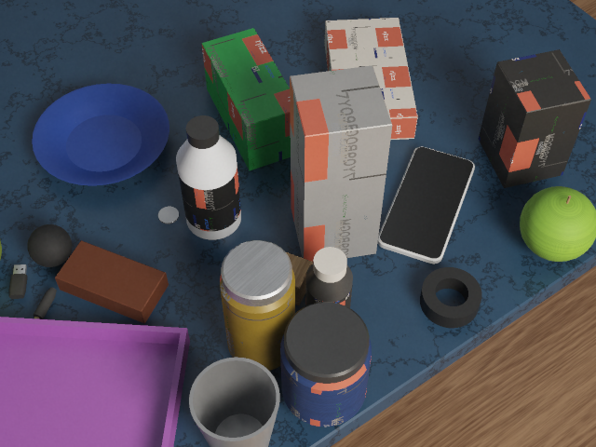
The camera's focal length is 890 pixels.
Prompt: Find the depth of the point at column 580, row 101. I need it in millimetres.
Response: About 868 millimeters

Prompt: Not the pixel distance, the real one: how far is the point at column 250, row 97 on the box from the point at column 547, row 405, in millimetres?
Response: About 968 millimeters

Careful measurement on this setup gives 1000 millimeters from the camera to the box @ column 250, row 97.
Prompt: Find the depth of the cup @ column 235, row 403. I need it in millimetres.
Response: About 842 millimeters

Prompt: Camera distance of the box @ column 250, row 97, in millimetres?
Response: 1000 millimeters

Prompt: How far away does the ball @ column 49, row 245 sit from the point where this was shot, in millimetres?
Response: About 927 millimeters

